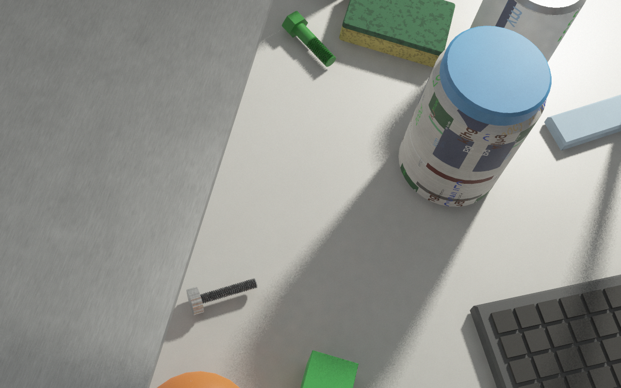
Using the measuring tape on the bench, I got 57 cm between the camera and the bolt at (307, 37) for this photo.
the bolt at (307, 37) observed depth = 57 cm.
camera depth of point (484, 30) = 47 cm.
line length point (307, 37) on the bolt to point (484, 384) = 25 cm.
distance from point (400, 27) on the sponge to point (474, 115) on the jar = 15 cm.
